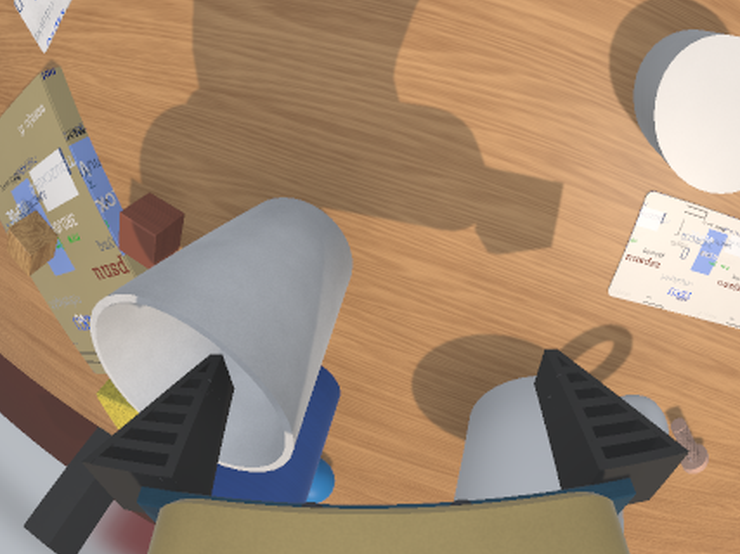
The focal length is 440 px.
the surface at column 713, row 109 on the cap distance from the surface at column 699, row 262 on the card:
8.1 cm
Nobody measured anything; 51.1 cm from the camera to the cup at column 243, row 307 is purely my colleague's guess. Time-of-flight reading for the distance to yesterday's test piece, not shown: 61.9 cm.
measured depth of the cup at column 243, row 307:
13.4 cm
